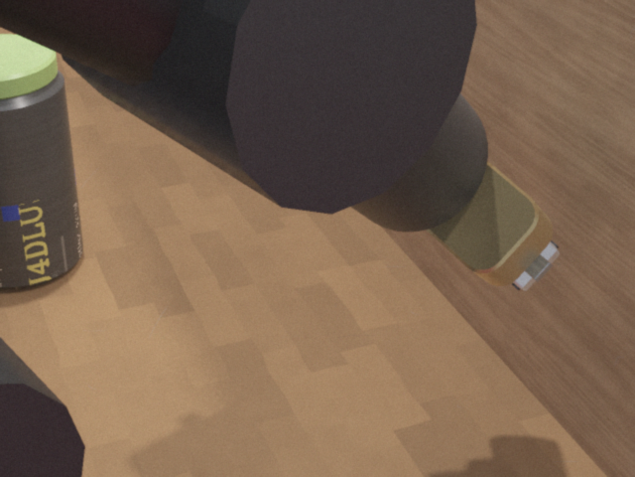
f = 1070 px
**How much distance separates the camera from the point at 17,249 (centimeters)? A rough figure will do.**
Approx. 71 centimetres

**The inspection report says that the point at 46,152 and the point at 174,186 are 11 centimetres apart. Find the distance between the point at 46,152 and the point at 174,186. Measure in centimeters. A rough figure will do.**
11 centimetres

